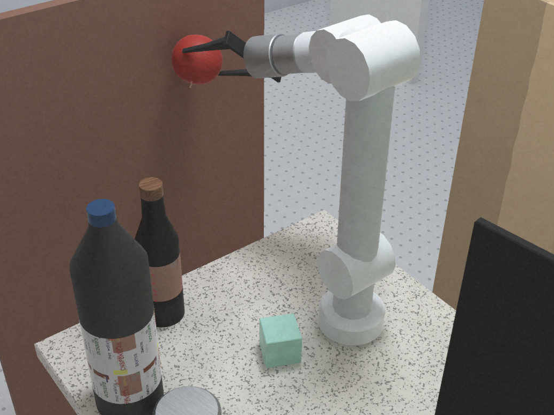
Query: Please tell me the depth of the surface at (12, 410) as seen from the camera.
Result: Around 194.7 centimetres
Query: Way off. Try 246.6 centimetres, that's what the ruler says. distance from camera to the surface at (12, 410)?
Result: 246.6 centimetres
